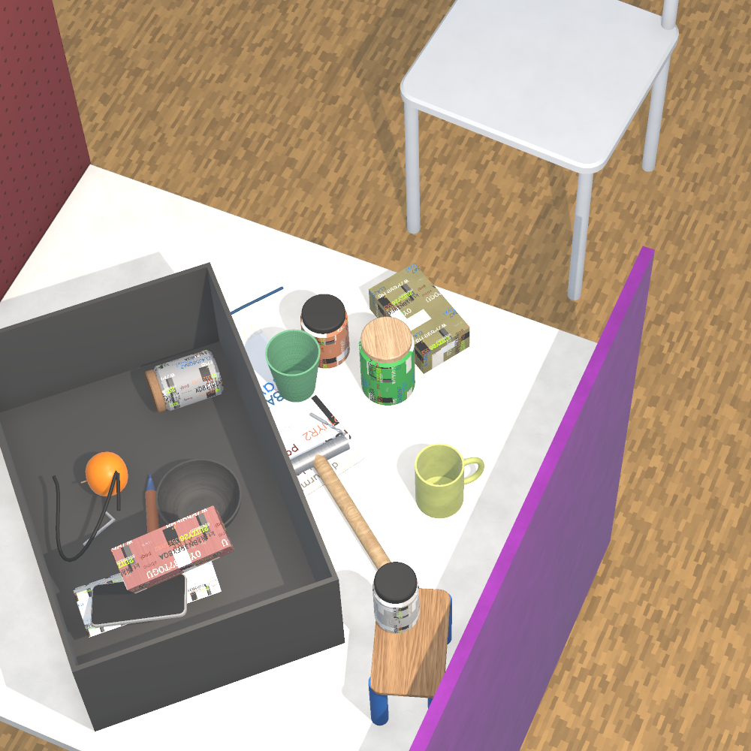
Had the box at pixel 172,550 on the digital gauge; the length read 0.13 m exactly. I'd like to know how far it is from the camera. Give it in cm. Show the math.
Real size = 13.0 cm (as stated)
Opposite edges: (120, 572), (224, 528)
Apparent size = √((224 - 120)² + (572 - 528)²) = 113 px
Focal length ≈ 2030 px
Distance from the camera = focal length · real size / apparent size = 2030 · 13.0 / 113 = 233.5 cm
